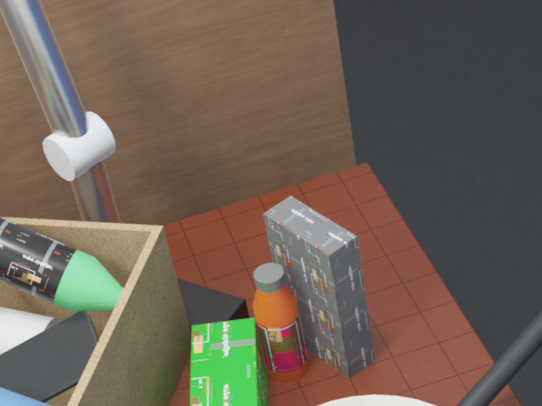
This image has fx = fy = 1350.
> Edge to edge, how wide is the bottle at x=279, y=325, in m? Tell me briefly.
That'd be about 0.04 m.
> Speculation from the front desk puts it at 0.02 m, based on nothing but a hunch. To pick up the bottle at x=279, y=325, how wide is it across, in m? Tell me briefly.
roughly 0.04 m
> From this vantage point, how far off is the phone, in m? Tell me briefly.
Approximately 1.34 m.
